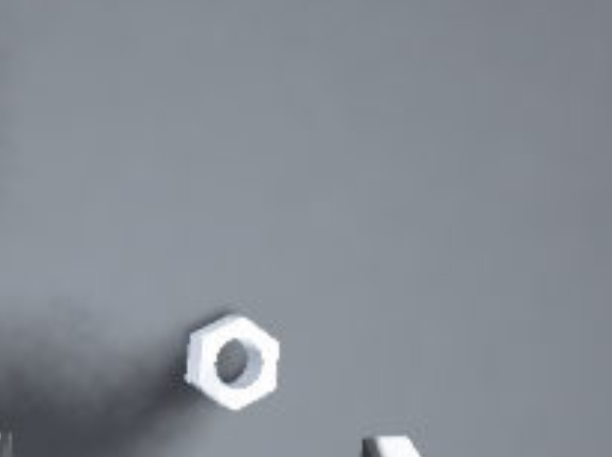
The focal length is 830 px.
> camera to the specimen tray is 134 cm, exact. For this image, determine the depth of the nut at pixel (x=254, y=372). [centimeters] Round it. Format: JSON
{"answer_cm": 20}
